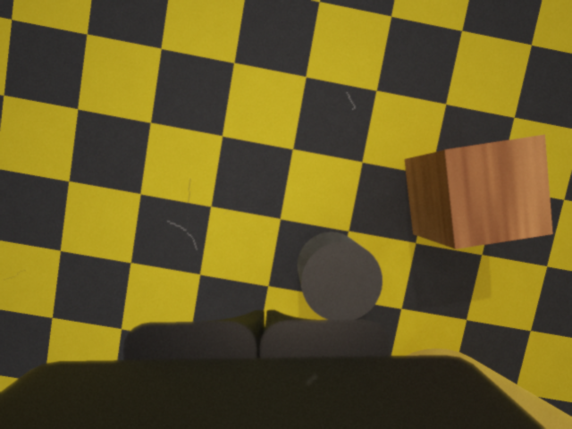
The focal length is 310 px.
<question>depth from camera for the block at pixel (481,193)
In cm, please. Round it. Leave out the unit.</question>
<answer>10</answer>
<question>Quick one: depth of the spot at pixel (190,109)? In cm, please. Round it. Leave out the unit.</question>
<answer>13</answer>
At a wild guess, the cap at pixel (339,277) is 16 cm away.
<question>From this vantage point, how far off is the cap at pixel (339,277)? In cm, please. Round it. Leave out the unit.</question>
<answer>11</answer>
